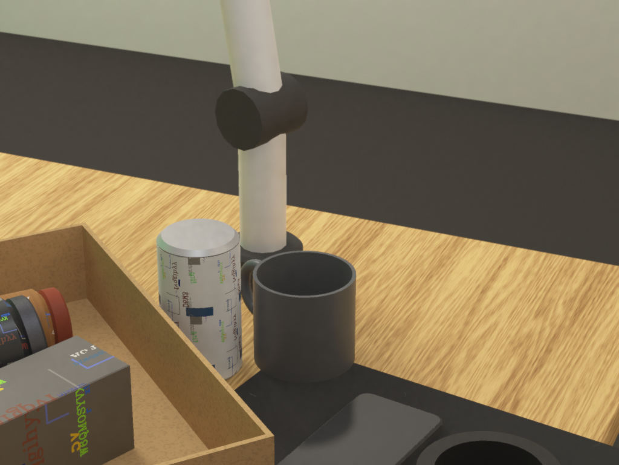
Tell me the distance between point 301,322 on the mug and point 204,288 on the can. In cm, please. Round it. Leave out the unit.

8

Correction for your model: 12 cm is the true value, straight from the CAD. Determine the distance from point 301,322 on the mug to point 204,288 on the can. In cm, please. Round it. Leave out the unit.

12

